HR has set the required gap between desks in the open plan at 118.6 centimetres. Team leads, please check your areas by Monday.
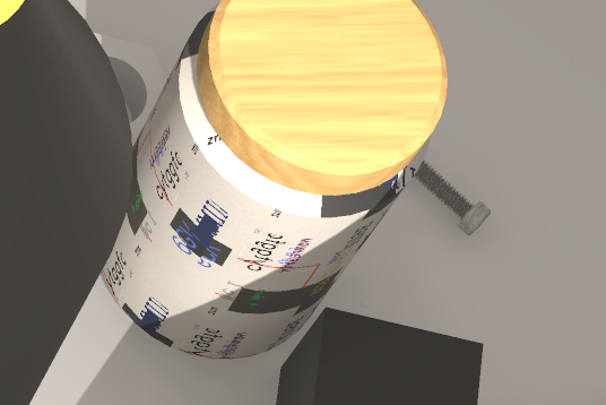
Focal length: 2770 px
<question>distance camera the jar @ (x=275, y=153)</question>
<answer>Roughly 61.9 centimetres.</answer>
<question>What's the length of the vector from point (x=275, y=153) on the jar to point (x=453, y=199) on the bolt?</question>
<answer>Roughly 14.2 centimetres.</answer>
